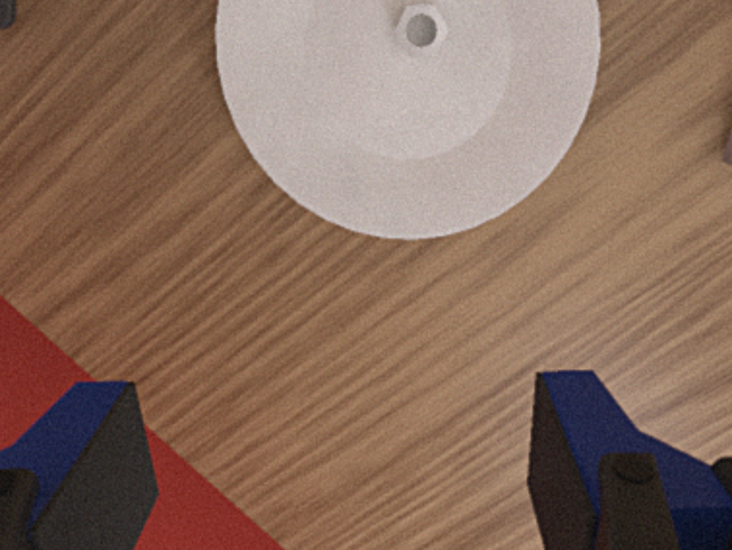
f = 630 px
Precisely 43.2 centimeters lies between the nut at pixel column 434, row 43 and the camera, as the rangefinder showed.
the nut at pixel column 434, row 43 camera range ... 43.2 centimeters
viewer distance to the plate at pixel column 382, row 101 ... 46.7 centimeters
